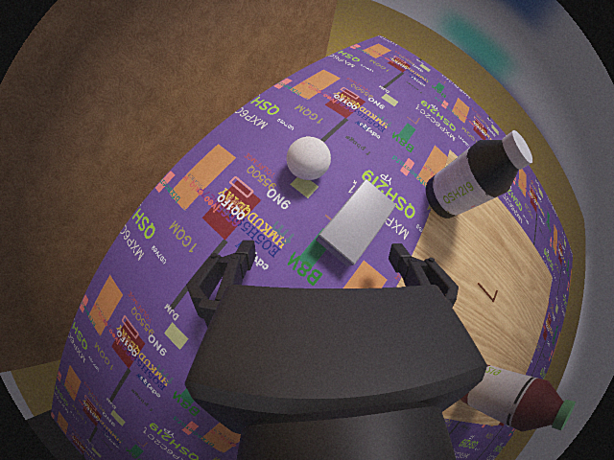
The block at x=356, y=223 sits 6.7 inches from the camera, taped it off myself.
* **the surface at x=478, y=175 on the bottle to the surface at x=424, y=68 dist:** 12.8 inches.
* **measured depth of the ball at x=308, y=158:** 6.4 inches.
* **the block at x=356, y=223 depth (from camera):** 6.7 inches.
